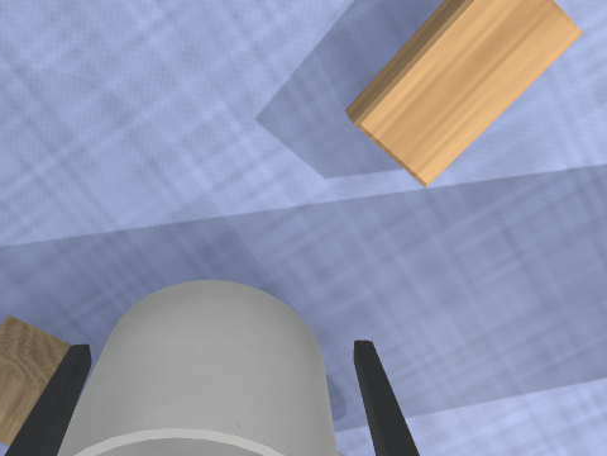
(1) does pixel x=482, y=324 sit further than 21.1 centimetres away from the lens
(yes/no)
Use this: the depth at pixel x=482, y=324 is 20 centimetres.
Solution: no
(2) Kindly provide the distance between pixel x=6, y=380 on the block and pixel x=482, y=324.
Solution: 16 centimetres
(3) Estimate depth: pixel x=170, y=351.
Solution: 14.9 centimetres
